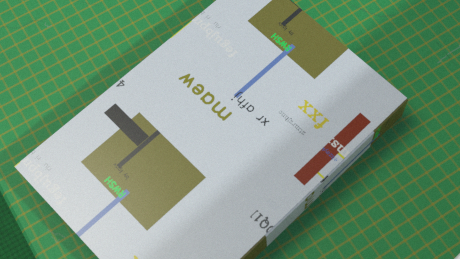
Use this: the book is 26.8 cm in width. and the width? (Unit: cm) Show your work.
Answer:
Actual span ≈ 26.8 cm (as stated)
So the width is 26.8 cm.
